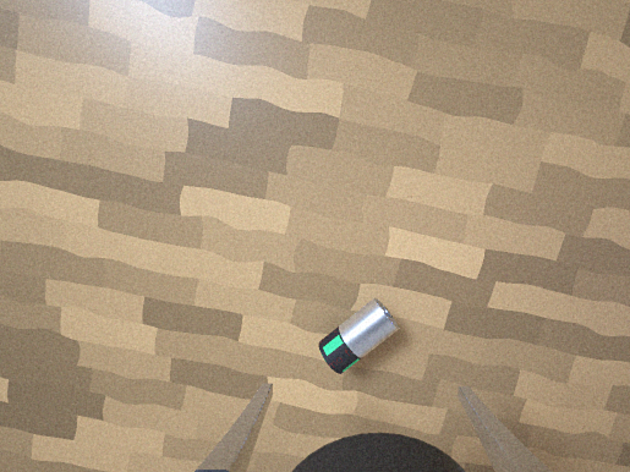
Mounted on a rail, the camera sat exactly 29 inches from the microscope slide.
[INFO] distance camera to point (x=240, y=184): 8.4 inches
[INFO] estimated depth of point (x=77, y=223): 8.9 inches
